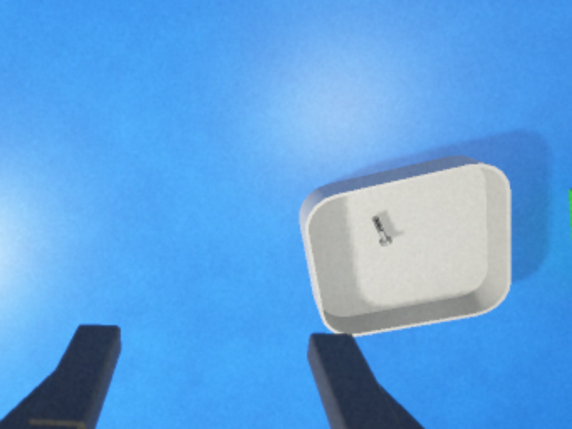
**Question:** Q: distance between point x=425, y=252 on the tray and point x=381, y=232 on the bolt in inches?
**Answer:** ~1.8 in

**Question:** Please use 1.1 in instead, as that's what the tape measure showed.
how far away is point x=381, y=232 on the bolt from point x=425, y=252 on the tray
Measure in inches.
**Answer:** 1.1 in

